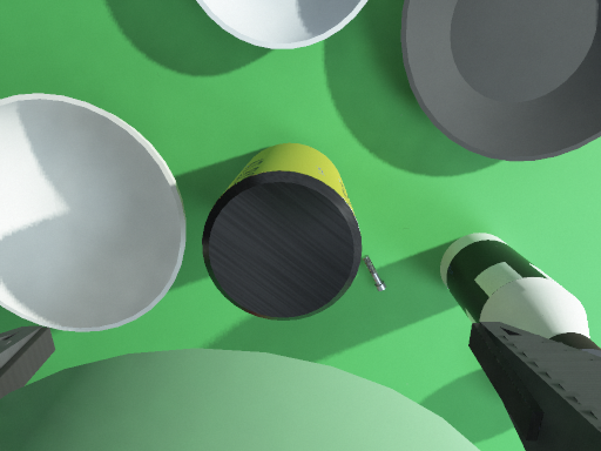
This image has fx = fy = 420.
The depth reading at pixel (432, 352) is 33.1 centimetres.
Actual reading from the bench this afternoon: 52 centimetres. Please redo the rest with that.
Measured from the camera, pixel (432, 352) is 52 centimetres away.
